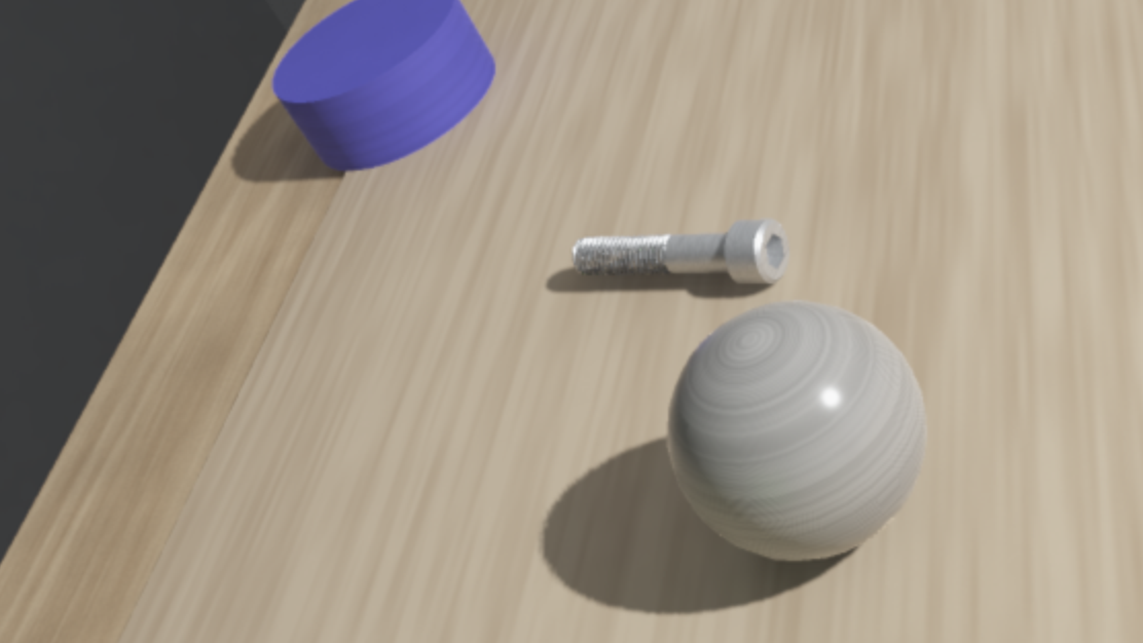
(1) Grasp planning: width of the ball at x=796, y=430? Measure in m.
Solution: about 0.038 m
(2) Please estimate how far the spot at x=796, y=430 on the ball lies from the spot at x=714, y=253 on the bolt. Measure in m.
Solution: about 0.088 m
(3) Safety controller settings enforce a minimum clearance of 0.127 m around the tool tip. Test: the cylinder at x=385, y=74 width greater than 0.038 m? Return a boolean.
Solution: true
